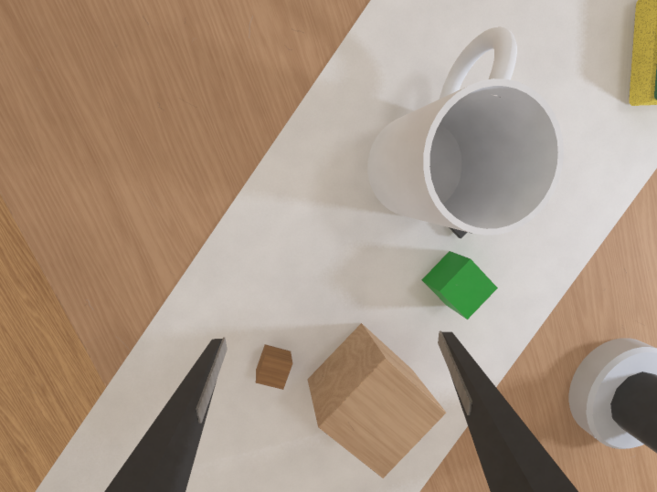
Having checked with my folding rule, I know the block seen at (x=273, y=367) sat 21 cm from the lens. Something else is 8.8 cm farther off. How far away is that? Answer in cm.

29.8 cm

